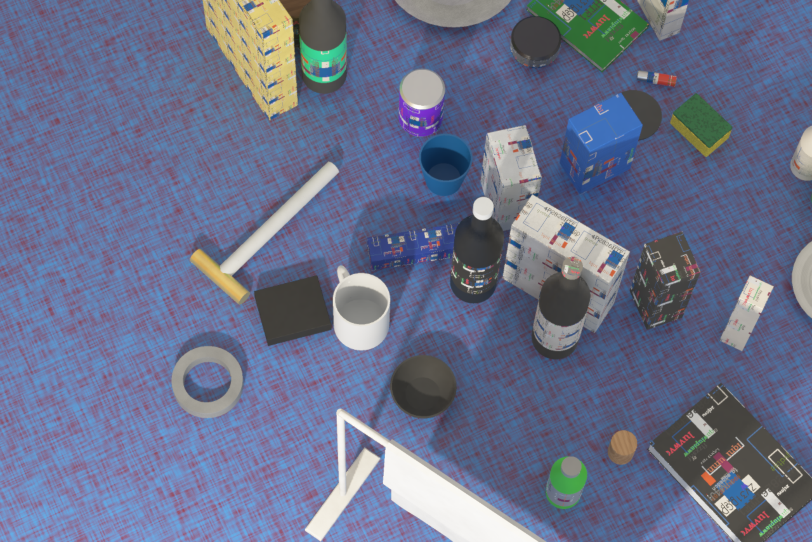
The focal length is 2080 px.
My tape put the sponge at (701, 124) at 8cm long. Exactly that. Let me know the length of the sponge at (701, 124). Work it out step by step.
Physical span = 8.0 cm (as stated)
So the length is 8.0 cm.
